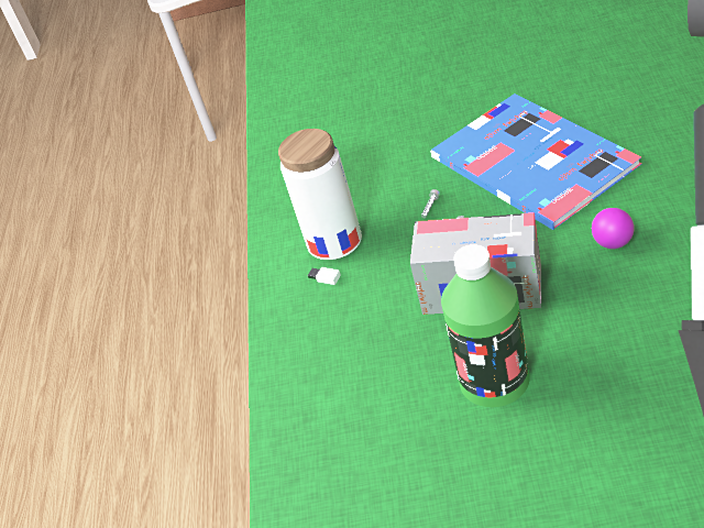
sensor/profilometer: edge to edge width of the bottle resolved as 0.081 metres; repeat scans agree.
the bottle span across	0.081 metres
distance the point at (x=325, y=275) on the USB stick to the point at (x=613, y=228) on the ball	0.387 metres
